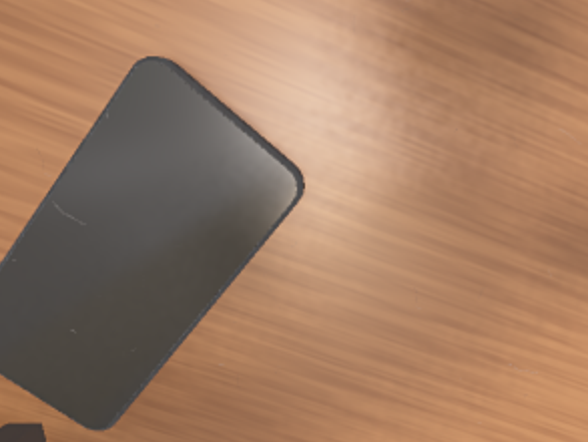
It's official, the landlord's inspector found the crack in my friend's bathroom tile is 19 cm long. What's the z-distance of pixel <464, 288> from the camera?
About 21.9 cm.
